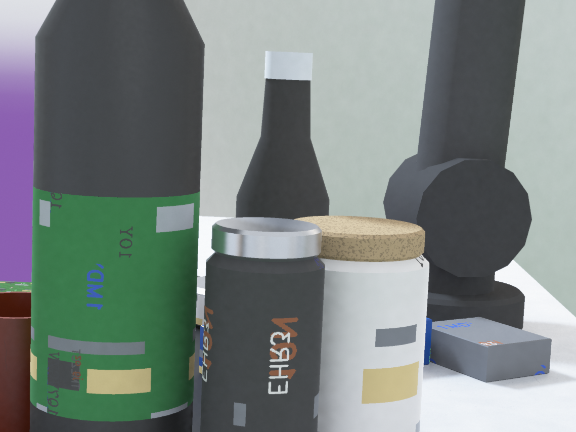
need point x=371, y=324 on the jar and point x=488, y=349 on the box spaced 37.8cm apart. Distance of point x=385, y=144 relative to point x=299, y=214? 421.7cm.
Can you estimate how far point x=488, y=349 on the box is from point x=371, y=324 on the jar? 24.4cm.
